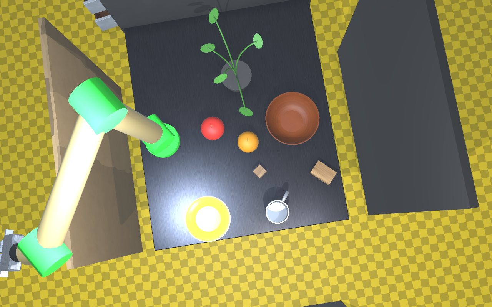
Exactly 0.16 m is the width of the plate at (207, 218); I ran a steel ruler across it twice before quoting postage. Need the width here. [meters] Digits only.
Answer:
0.16
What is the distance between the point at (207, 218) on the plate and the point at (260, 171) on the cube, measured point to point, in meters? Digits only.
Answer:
0.25
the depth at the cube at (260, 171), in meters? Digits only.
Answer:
1.93
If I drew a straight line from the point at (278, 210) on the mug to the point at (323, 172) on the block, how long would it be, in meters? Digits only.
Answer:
0.21
